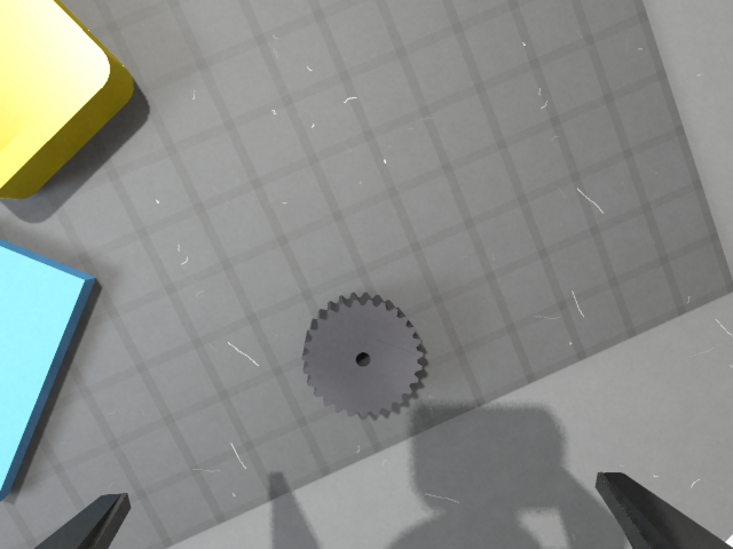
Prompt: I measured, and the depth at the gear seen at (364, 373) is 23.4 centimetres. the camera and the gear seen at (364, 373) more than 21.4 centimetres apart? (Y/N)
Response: Y

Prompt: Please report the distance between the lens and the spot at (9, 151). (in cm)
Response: 21 centimetres

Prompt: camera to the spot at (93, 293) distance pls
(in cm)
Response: 24.5 centimetres

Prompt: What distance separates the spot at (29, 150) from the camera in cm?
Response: 21.1 centimetres

